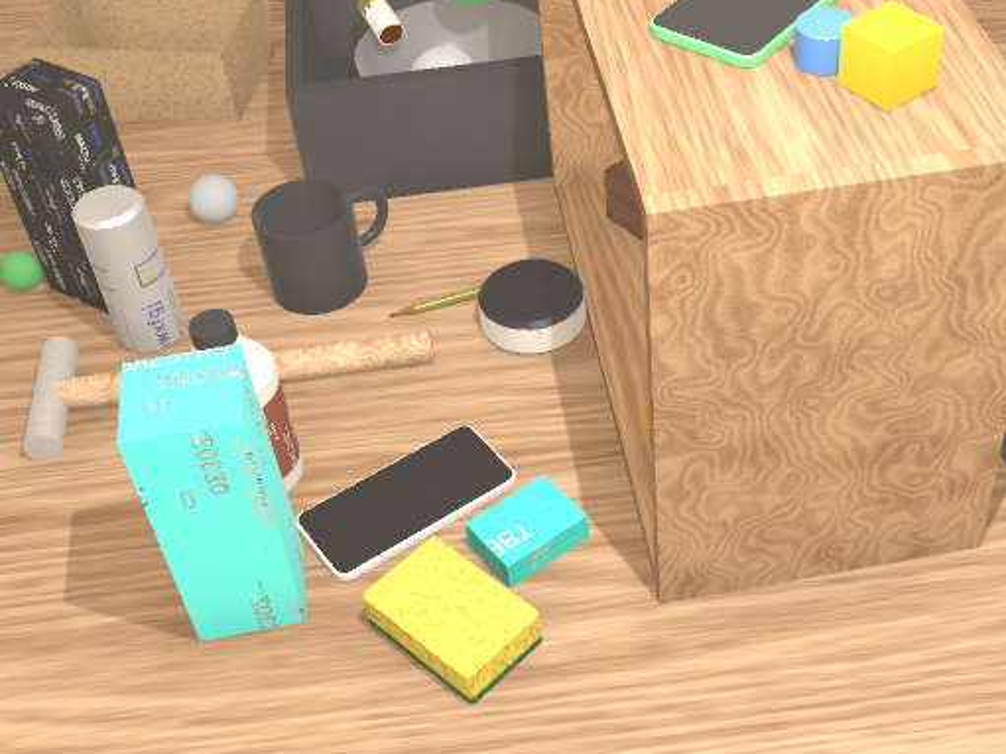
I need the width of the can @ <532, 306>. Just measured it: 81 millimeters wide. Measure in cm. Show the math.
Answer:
Real size ≈ 8.1 cm, as given
There's nothing to calculate: the width is 8.1 cm.
